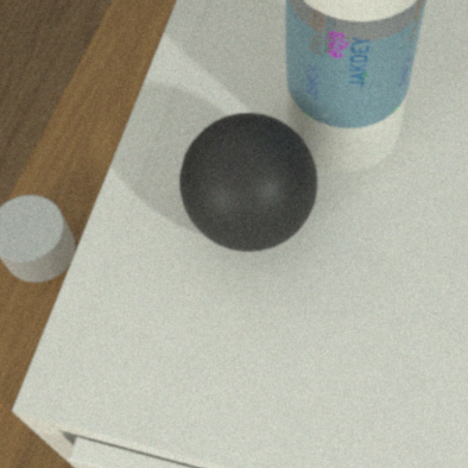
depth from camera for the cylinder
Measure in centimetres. 63 centimetres.
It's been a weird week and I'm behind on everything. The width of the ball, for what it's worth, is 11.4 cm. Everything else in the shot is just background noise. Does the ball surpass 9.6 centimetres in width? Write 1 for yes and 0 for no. 1
